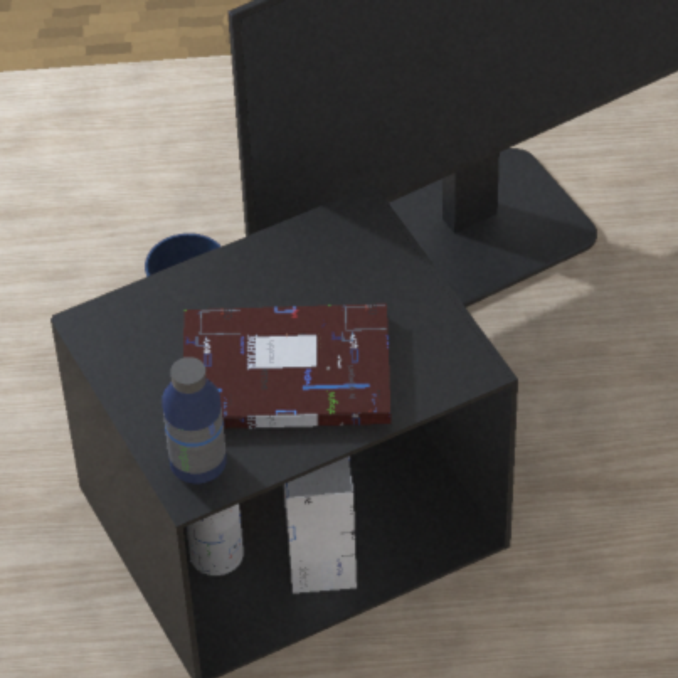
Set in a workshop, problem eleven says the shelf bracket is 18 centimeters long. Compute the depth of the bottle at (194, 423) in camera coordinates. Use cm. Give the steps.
Physical size ≈ 4.8 cm
Opposite edges: (166, 423), (221, 416)
Size in the image = sqrt((221 - 166)^2 + (423 - 416)^2) = 55 px
Focal length ≈ 2640 px
Distance = focal length * physical size / size in the image = 2640 * 4.8 / 55 = 230.4 cm
